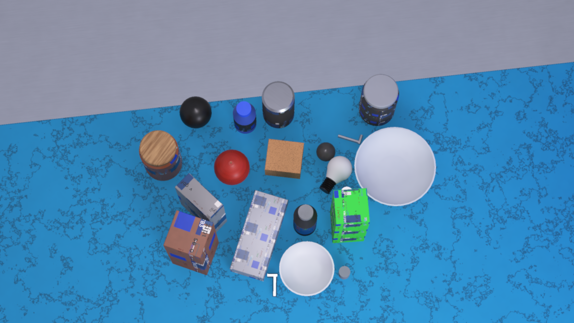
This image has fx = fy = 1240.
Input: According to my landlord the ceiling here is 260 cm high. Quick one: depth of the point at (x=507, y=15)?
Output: 342 cm
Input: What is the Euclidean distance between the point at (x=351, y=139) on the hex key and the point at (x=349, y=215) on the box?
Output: 28 cm
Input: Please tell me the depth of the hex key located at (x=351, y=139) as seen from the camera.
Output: 258 cm
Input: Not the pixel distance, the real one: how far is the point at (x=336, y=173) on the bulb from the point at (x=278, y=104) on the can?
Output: 19 cm
